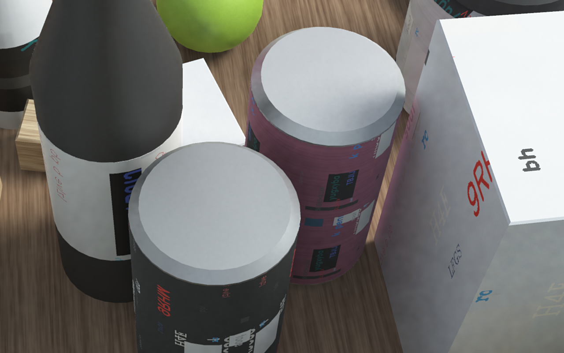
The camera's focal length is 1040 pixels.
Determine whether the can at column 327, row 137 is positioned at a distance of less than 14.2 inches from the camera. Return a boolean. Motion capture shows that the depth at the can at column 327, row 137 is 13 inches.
True
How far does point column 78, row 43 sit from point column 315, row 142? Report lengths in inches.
3.2 inches
